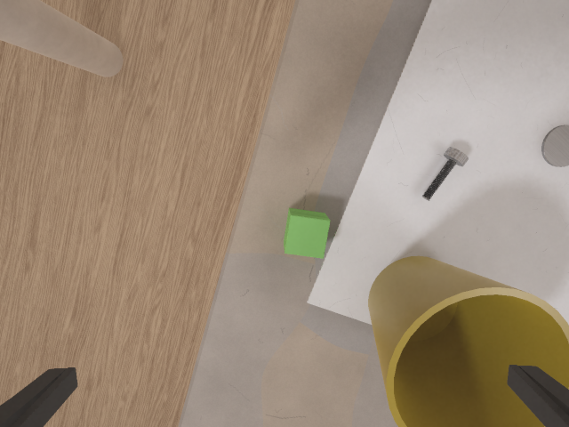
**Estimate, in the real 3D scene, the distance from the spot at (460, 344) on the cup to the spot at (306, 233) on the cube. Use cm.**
About 10.9 centimetres.

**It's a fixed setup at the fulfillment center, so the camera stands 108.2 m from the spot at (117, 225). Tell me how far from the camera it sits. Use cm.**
I think there's been a mix-up: it looks like 108.2 centimetres, not 108.2 m.

